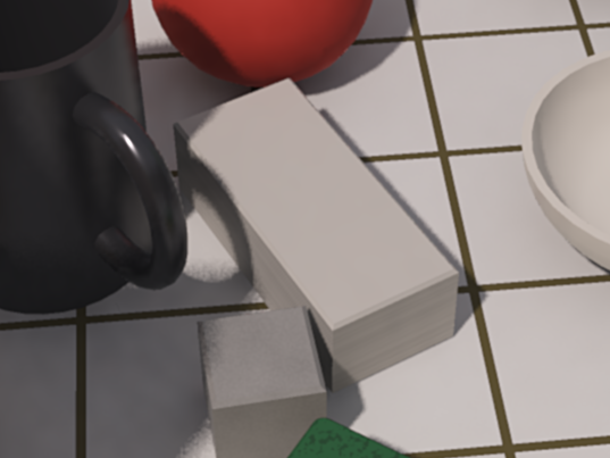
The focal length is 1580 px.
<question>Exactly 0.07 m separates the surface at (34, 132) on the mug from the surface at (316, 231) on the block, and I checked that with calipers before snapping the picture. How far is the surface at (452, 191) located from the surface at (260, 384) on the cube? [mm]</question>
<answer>Straight line: 98 millimetres.</answer>
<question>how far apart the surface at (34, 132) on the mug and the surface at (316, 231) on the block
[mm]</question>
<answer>I get 70 millimetres.</answer>
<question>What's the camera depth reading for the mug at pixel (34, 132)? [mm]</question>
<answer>The camera is 341 millimetres from the mug at pixel (34, 132).</answer>
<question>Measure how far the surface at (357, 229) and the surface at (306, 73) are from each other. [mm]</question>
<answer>I get 69 millimetres.</answer>
